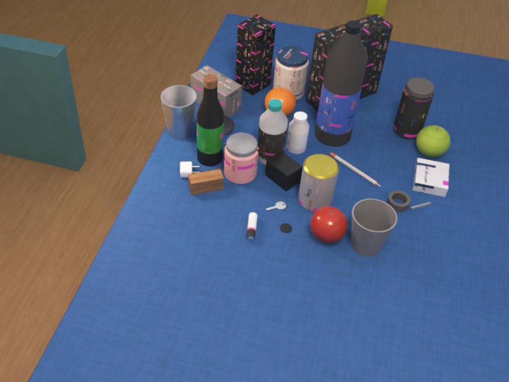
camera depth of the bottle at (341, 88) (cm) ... 141
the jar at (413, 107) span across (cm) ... 7
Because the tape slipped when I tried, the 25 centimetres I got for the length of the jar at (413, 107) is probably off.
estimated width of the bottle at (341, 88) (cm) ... 9
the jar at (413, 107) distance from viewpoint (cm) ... 147
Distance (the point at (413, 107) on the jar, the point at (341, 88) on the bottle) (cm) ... 20
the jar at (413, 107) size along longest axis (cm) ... 15
